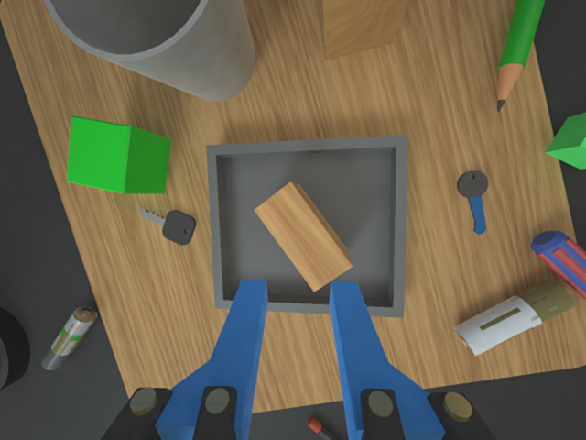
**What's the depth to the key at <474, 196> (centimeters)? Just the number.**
18.3

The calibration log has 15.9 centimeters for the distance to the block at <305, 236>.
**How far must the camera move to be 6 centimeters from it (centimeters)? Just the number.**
9.9

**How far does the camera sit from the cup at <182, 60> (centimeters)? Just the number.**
12.7

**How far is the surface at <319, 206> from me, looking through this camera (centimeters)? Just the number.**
20

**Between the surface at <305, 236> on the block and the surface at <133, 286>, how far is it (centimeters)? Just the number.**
18.1

